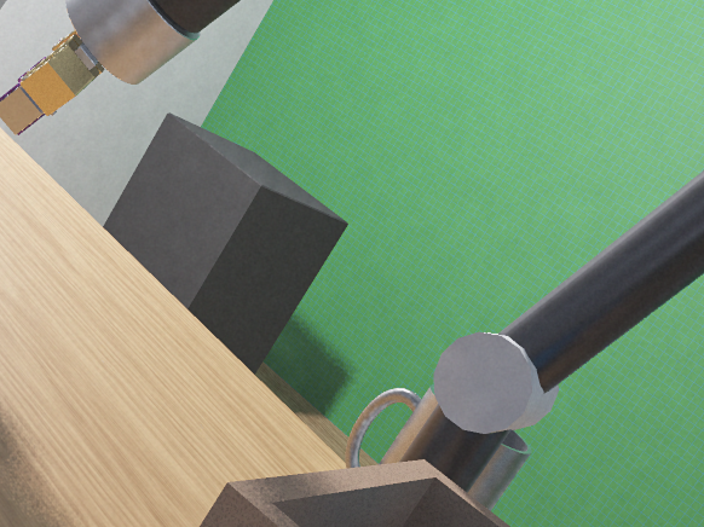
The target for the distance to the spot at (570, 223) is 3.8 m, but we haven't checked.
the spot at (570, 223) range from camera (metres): 3.911
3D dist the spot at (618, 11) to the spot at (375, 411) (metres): 3.351
